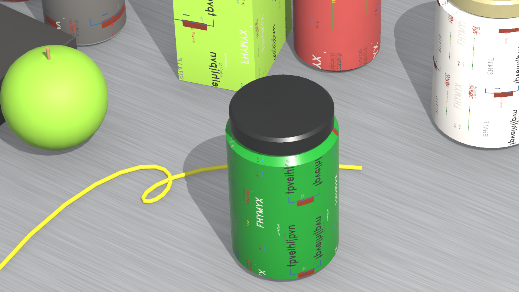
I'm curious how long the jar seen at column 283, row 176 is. 14 centimetres.
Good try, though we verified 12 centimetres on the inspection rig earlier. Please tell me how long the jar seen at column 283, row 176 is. 12 centimetres.
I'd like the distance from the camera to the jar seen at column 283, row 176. 94 centimetres.
